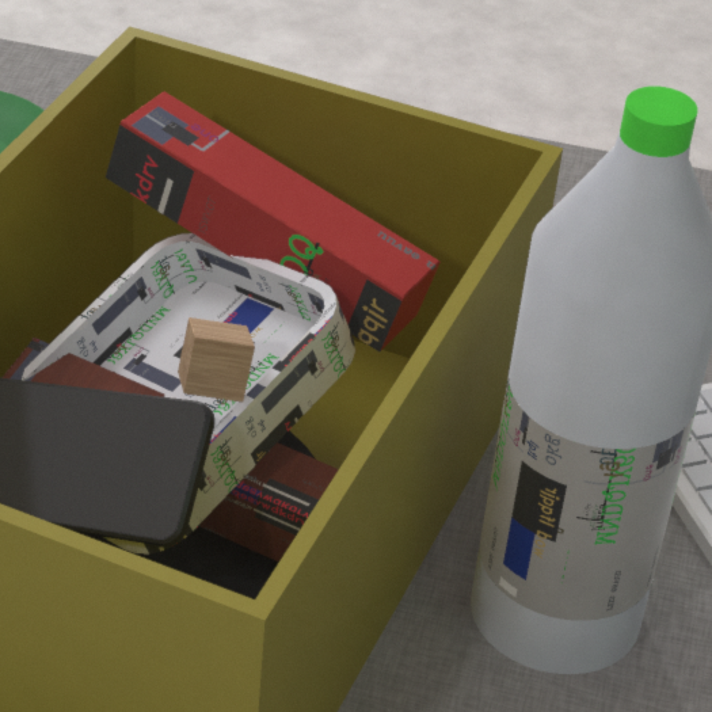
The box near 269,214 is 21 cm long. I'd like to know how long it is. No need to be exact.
21 cm
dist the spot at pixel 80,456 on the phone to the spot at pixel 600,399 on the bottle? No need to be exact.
roughly 28 cm
